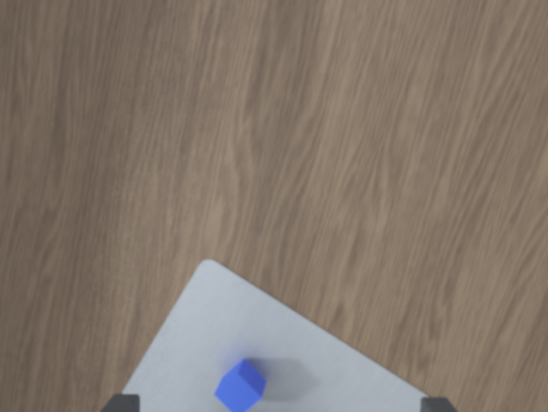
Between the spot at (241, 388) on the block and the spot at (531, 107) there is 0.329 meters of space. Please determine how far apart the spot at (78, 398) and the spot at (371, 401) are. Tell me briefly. It comes to 0.28 meters.
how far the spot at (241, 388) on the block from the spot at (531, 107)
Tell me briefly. Straight line: 0.329 meters.
